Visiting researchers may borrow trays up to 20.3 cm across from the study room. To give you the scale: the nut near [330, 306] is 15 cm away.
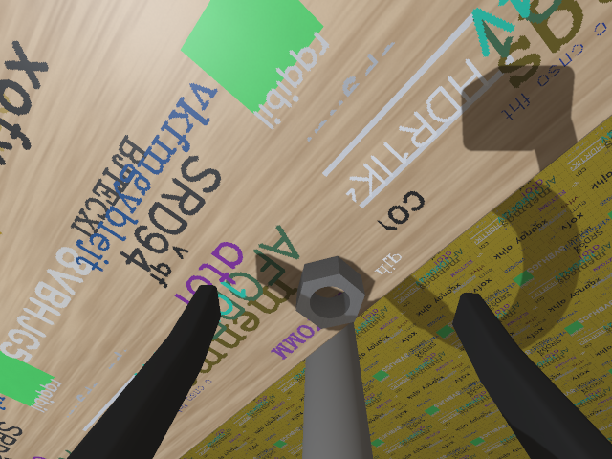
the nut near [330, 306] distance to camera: 15 cm
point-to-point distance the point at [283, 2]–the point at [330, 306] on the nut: 11.7 cm
